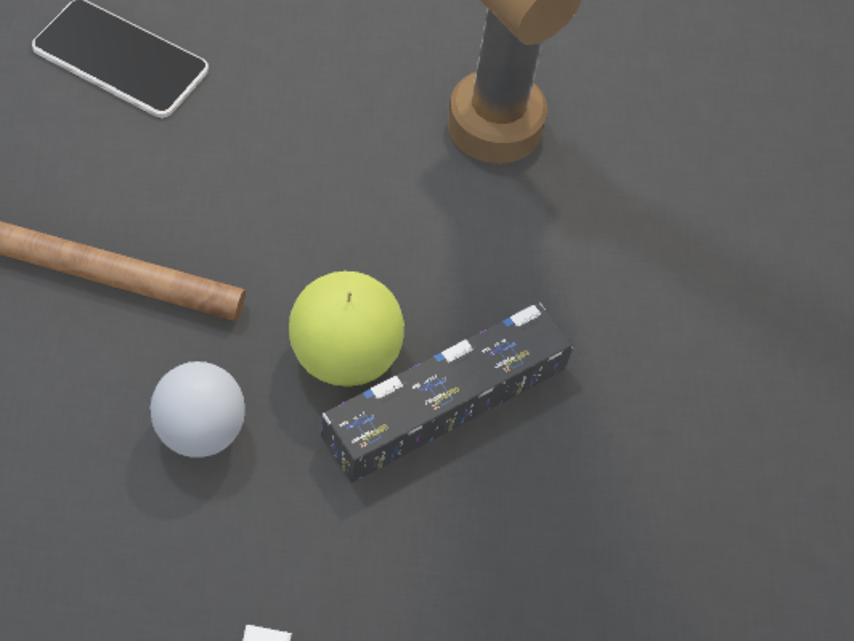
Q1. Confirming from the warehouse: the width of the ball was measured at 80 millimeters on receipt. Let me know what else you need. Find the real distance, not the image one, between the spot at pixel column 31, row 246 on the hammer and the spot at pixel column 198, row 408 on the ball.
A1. Approximately 266 millimeters.

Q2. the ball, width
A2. 80 millimeters.

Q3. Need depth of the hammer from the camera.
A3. Approximately 1409 millimeters.

